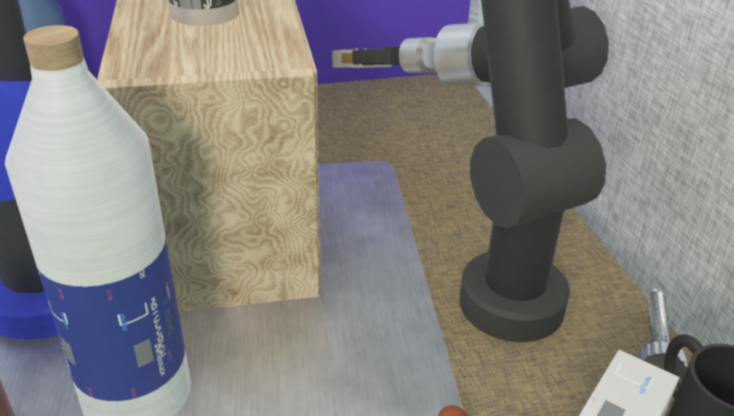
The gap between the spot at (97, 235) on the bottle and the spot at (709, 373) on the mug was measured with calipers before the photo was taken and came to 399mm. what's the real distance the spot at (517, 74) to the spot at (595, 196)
Approx. 110mm.
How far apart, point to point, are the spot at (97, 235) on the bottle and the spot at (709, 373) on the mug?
399mm.
